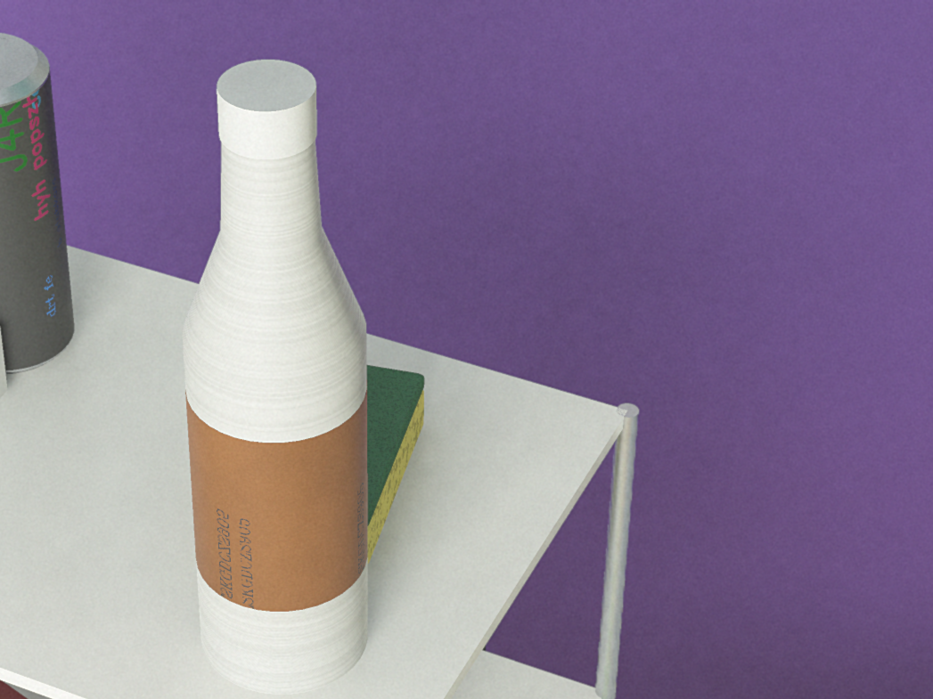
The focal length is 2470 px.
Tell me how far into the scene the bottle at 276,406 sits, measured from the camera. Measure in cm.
78.5 cm.

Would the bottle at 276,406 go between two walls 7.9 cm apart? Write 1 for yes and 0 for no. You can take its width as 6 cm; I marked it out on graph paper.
1

